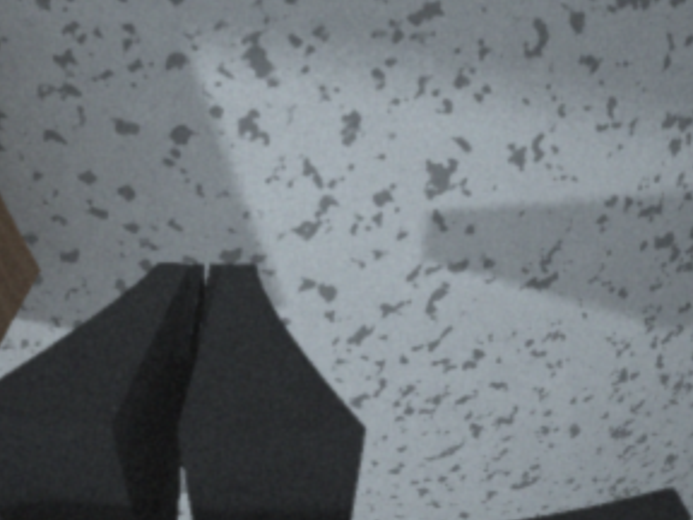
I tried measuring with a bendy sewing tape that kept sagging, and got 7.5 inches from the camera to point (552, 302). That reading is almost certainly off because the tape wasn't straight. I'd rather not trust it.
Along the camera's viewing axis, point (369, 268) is 5.7 inches out.
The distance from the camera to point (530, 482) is 8.1 inches.
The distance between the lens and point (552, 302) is 6.2 inches.
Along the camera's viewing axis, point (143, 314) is 2.8 inches out.
